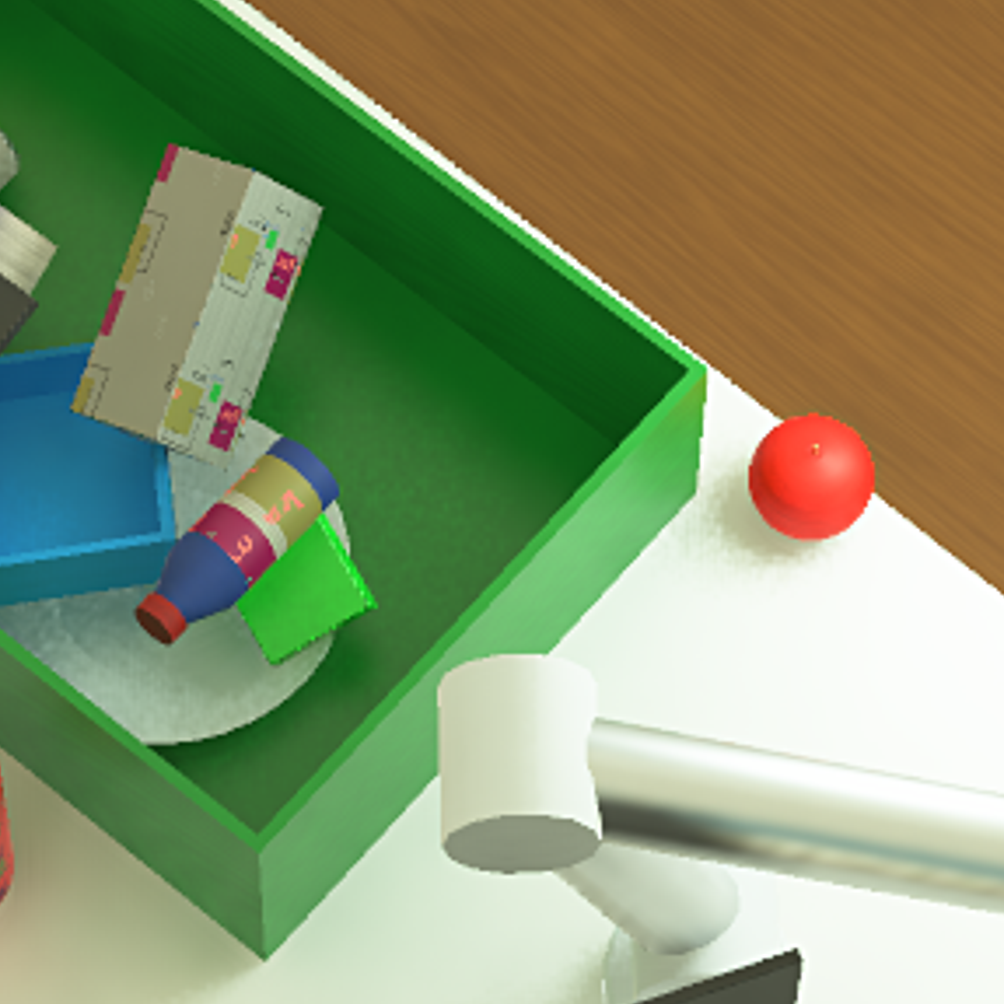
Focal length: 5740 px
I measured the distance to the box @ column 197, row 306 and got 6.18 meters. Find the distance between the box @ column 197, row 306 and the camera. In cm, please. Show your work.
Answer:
Depth = 618.0 cm (as stated)
There's nothing to calculate: the depth is 618.0 cm.
